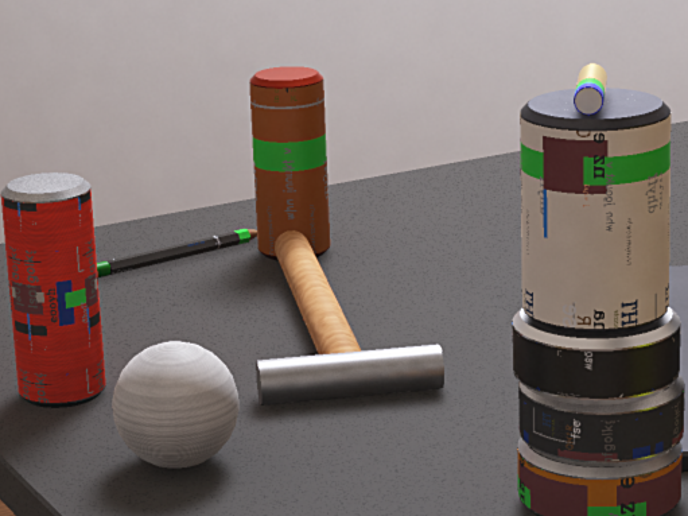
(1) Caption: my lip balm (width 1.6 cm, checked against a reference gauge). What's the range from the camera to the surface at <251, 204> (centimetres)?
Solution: 167
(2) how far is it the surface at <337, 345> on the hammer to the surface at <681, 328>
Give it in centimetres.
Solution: 22.1
